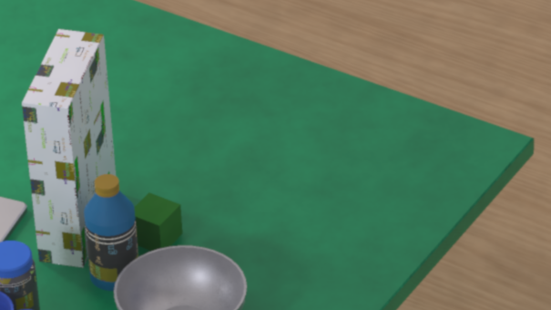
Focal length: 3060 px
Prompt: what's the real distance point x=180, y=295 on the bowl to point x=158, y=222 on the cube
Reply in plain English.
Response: A string stretched from point x=180, y=295 on the bowl to point x=158, y=222 on the cube would measure 0.11 m.

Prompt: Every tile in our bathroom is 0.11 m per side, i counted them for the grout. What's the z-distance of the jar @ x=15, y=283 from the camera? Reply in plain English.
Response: Along the camera's viewing axis, the jar @ x=15, y=283 is 3.69 m out.

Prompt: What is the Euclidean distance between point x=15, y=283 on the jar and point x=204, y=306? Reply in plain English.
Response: The segment joining point x=15, y=283 on the jar and point x=204, y=306 has a length of 0.25 m.

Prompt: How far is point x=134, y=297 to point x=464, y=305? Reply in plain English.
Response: Between point x=134, y=297 and point x=464, y=305, the distance is 1.3 m.

